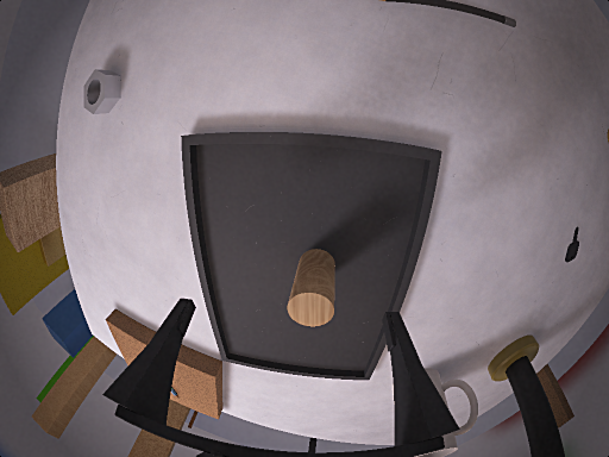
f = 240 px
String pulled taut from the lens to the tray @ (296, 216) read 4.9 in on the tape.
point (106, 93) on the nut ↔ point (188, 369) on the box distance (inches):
9.4
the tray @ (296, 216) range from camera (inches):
4.9
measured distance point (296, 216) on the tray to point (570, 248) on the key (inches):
8.9
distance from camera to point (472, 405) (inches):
4.7
